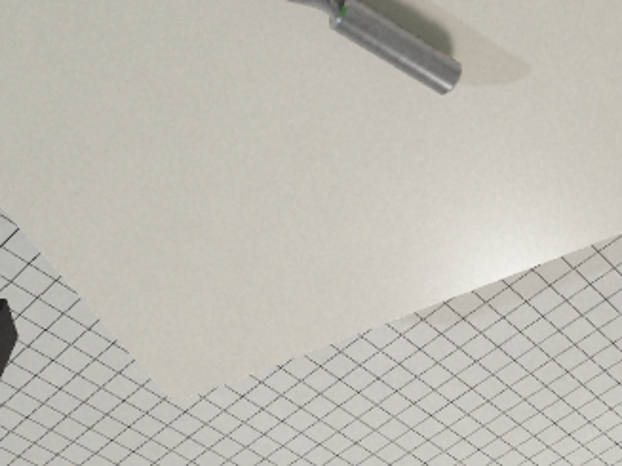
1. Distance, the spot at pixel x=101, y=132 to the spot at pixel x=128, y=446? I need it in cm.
Just about 21.1 cm.
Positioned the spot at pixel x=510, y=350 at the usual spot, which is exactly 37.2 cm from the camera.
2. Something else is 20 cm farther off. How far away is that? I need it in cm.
That comes to 57.2 cm.
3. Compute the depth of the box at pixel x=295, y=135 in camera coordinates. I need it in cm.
The depth is 24 cm.
